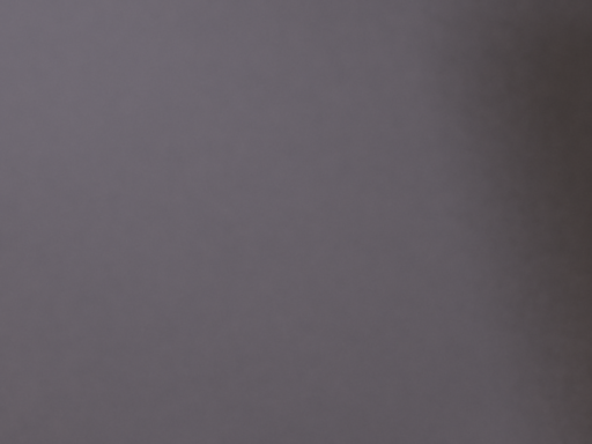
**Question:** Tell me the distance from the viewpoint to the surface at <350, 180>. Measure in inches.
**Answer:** About 1.1 in from the camera.

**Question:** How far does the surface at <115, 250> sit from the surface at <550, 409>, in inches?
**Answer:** approx 1.6 in

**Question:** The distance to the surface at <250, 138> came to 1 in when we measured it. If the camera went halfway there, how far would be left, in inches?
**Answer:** It works out to 0.5 in.

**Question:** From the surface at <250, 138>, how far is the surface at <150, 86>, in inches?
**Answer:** It comes to 0.3 in.

